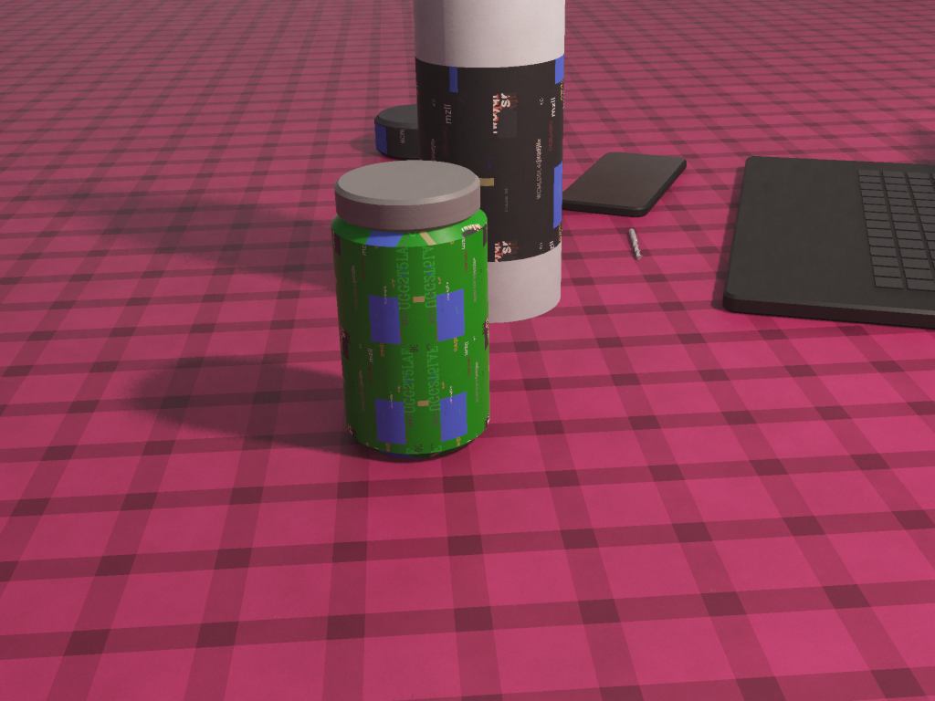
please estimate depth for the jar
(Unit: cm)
49.8 centimeters
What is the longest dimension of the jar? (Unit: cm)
14.1 centimeters
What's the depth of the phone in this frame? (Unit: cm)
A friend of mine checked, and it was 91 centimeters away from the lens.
91 centimeters
